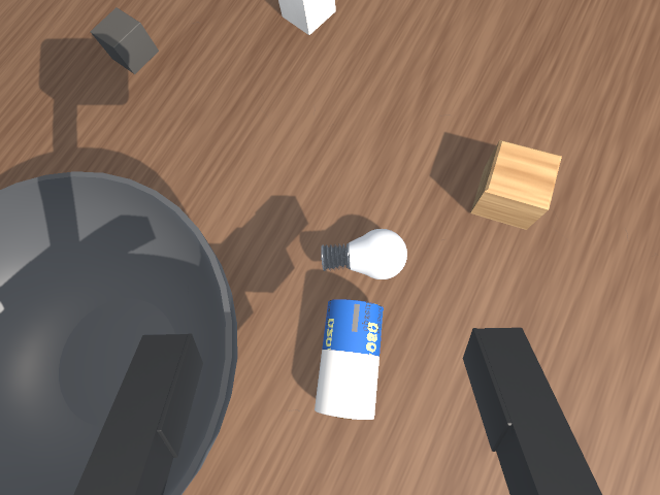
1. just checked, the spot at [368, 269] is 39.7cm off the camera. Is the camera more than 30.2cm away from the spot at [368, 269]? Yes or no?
Yes.
